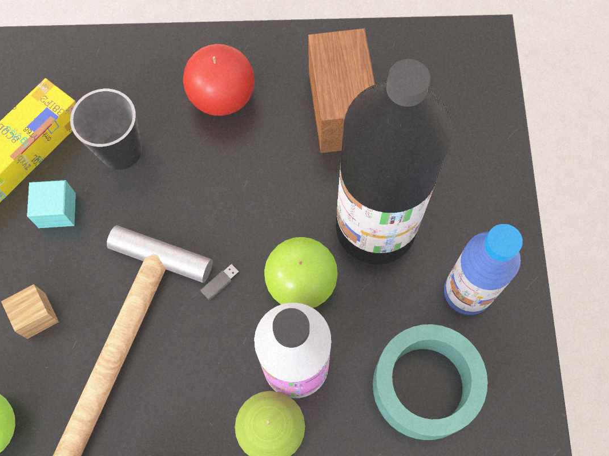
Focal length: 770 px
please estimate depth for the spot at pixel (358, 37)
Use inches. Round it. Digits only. 33
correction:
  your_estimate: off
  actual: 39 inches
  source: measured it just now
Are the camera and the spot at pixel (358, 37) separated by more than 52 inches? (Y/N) N
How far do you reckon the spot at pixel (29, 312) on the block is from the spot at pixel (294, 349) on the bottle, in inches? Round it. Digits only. 14
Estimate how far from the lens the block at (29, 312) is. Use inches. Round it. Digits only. 36
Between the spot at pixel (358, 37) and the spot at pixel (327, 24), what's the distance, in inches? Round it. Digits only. 5
